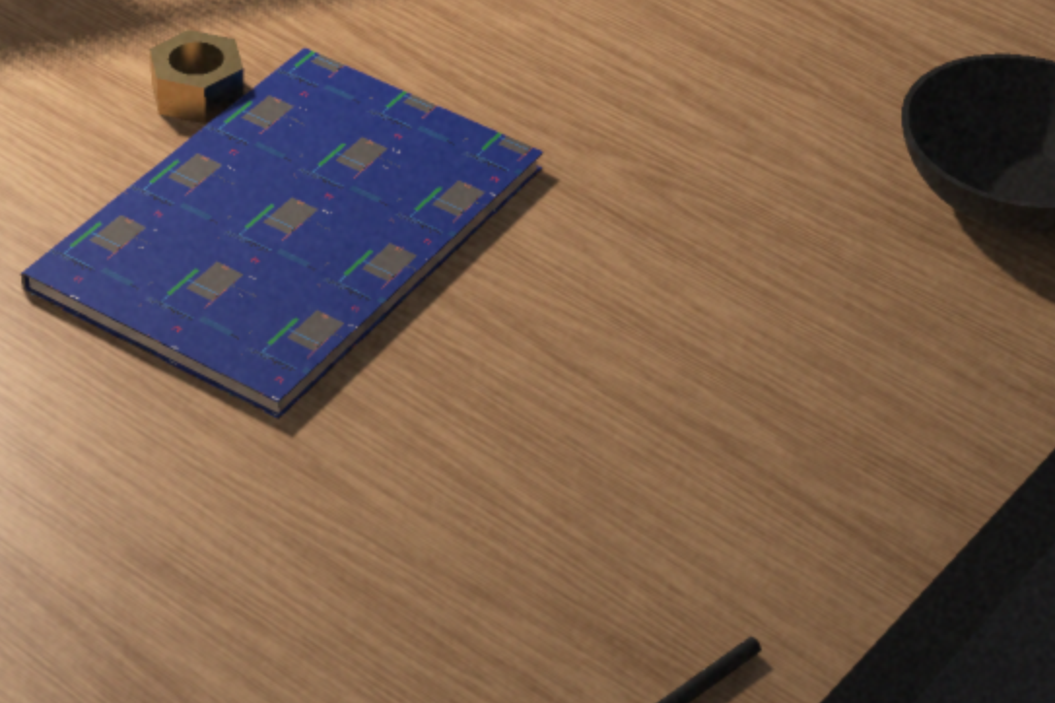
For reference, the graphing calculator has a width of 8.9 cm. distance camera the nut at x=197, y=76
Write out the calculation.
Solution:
Actual span ≈ 3.9 cm
Edge pixels: (152, 80), (241, 73)
Apparent span = √((241 - 152)² + (80 - 73)²) = 89 px
Focal length ≈ 2600 px
Depth = focal length · actual span / apparent span = 2600 · 3.9 / 89 = 113.9 cm
